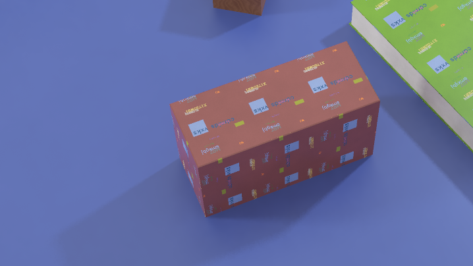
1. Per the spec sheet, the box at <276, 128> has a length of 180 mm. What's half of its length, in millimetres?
90 mm
